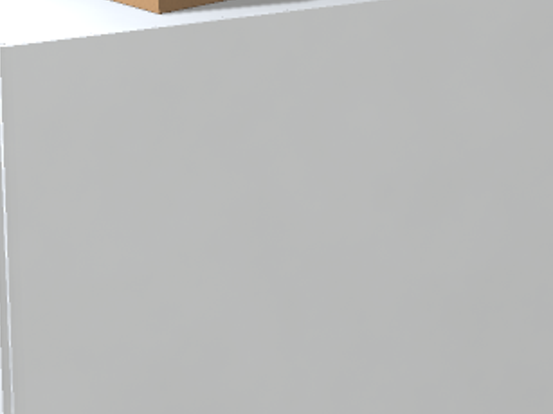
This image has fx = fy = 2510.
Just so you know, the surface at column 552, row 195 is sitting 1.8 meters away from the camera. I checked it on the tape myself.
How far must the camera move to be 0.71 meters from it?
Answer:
1.09 meters
